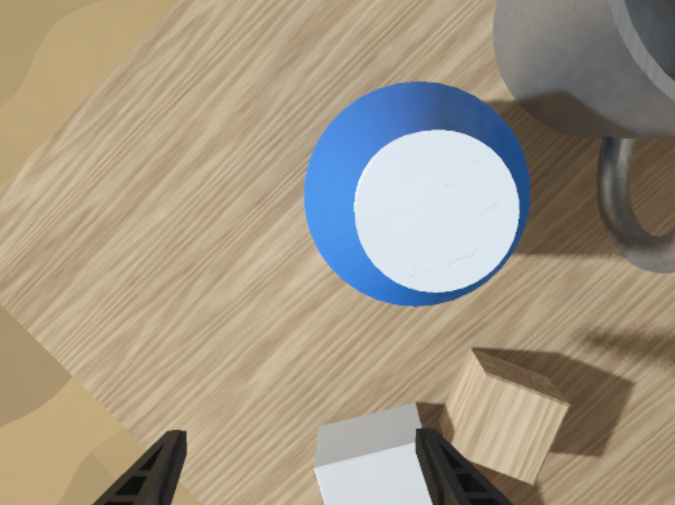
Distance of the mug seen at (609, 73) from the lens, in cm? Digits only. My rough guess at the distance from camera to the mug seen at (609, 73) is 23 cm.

17

